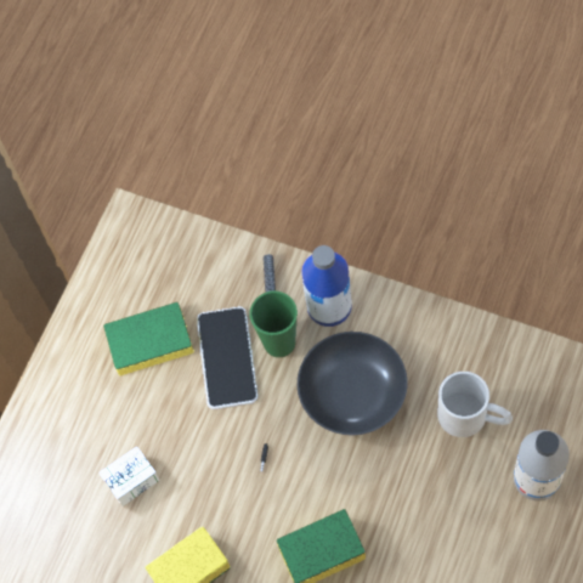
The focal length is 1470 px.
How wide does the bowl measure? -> 0.15 m wide.
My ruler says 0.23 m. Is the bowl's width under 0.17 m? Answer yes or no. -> no
